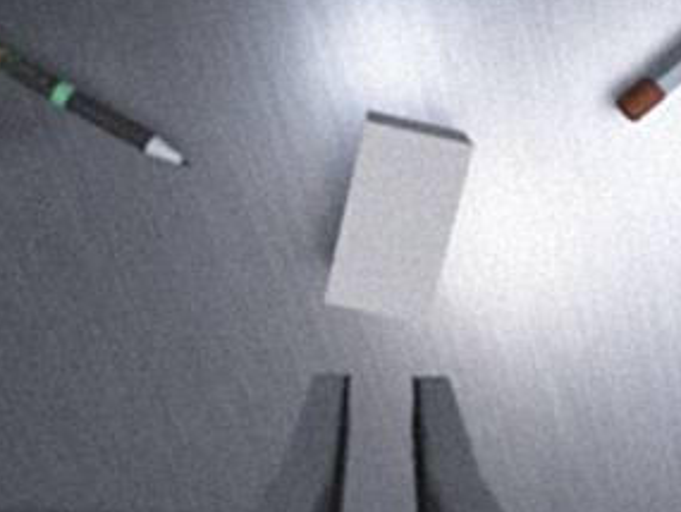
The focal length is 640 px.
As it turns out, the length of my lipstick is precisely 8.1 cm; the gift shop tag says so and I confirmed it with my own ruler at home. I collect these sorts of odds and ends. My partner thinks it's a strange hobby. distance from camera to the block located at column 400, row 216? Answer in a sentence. The z-distance from the camera to the block located at column 400, row 216 is 18.8 cm.
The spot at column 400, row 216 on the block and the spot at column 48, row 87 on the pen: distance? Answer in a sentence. Measured point to point, the spot at column 400, row 216 on the block and the spot at column 48, row 87 on the pen are 11.5 cm apart.
